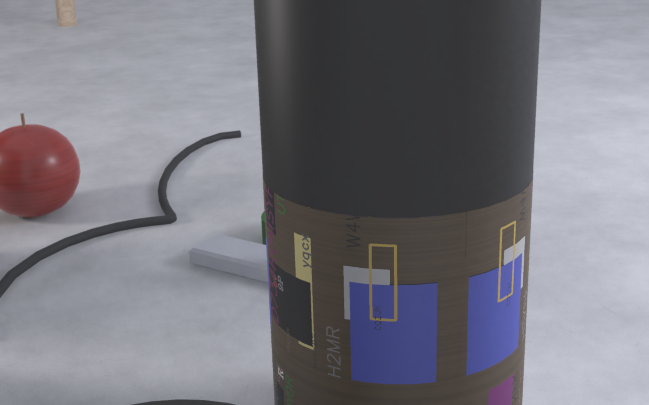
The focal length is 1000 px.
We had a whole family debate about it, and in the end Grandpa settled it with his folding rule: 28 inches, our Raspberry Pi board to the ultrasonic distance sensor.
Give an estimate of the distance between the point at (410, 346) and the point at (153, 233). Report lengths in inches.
16.5 inches
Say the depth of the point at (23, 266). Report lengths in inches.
24.9 inches
